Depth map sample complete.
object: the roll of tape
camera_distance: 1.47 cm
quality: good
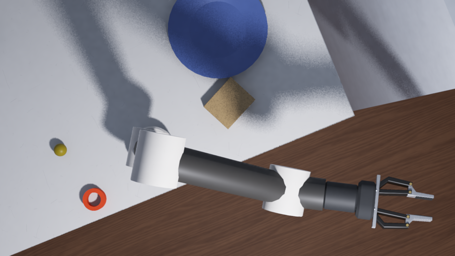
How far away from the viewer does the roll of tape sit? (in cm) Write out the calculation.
1.47 cm can't be right, so I'll go by the picture.
True size ≈ 5.4 cm
Endpoints: (83, 204), (105, 194)
Size in pixels = √((105 − 83)² + (204 − 194)²) = 24 px
Focal length ≈ 650 px
Depth = focal length × true size ÷ size in pixels = 650 × 5.4 ÷ 24 = 146.3 cm
